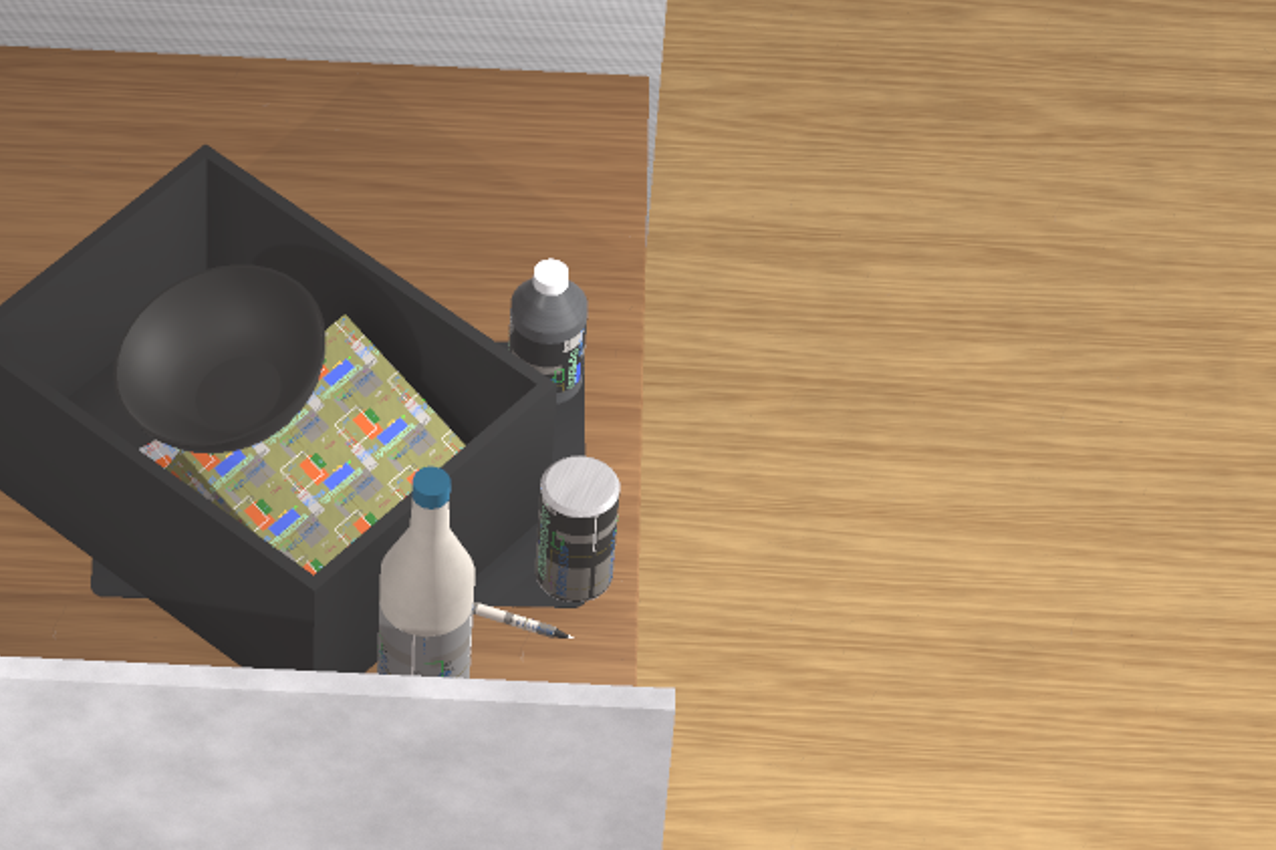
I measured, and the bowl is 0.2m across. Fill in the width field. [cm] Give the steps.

Actual span = 20.0 cm (from the question)
Answer: 20.0 cm
